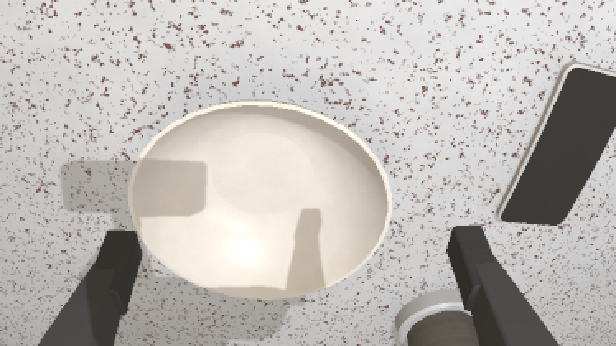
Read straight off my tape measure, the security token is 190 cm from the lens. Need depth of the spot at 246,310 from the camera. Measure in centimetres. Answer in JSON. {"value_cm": 47.2}
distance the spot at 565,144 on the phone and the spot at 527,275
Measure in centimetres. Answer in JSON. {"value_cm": 16.9}
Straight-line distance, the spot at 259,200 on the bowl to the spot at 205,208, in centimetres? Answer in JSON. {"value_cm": 4.3}
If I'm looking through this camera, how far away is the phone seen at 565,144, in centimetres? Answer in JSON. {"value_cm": 35.1}
